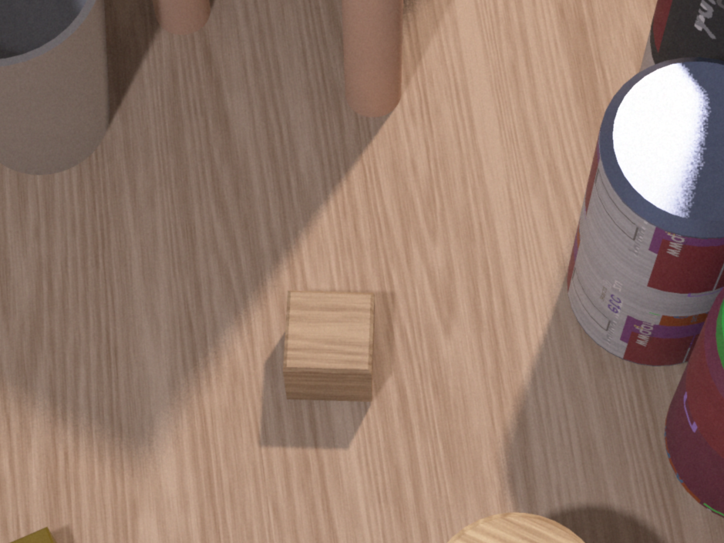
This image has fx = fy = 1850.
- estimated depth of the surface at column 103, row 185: 73 centimetres
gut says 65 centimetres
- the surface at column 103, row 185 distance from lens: 73 centimetres
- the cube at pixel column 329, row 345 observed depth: 67 centimetres
